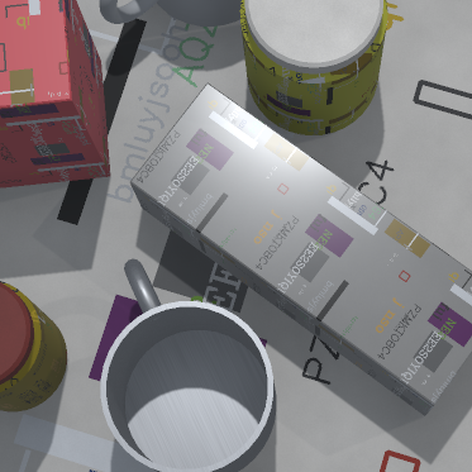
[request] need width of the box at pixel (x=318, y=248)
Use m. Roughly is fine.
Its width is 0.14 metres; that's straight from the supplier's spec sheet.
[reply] 0.14 metres
